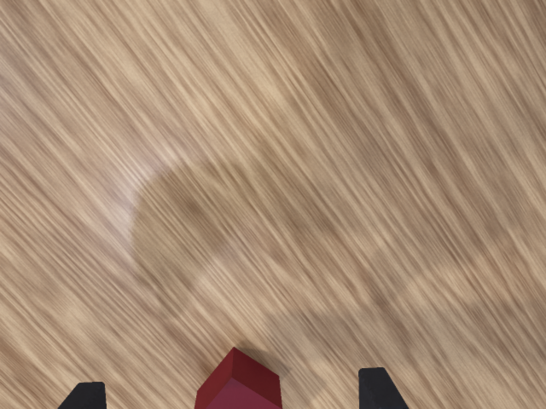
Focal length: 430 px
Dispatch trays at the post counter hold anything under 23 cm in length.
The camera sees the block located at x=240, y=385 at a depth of 18.5 cm.
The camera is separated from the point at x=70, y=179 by 18.3 cm.
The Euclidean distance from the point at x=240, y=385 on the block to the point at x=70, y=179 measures 11.4 cm.
